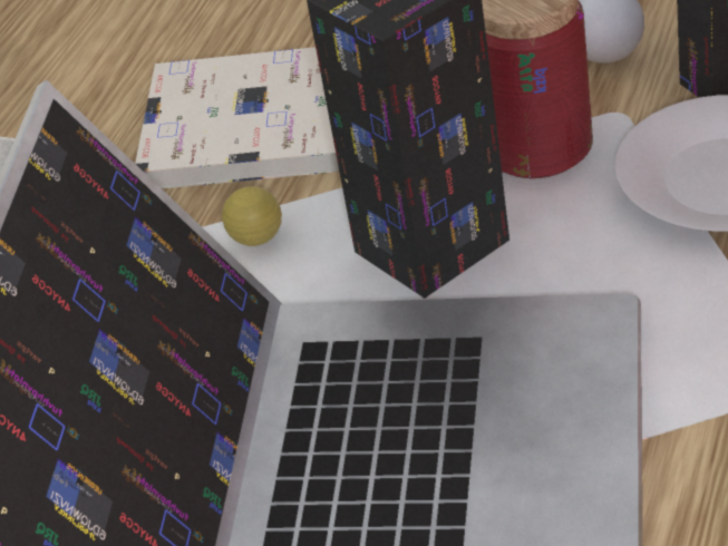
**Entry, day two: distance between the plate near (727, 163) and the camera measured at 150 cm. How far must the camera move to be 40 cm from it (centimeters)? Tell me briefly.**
That comes to 110 cm.

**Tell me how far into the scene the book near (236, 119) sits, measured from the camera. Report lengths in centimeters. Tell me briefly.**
The depth is 162.2 cm.

